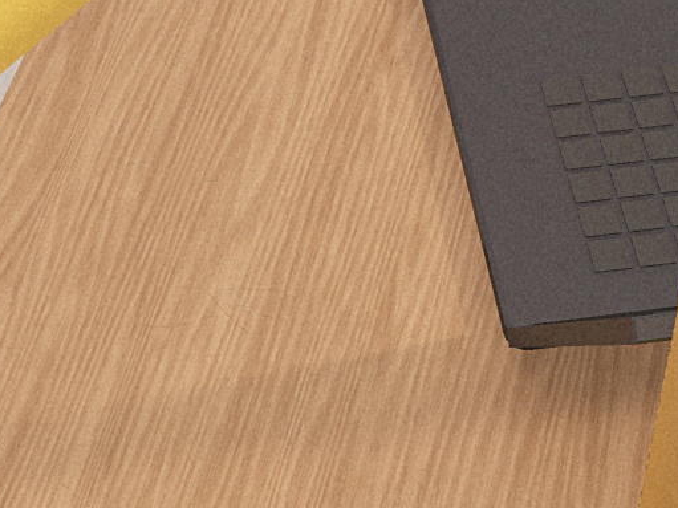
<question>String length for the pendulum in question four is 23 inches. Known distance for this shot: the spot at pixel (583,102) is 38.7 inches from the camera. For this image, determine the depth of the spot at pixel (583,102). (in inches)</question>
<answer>38.7 inches</answer>
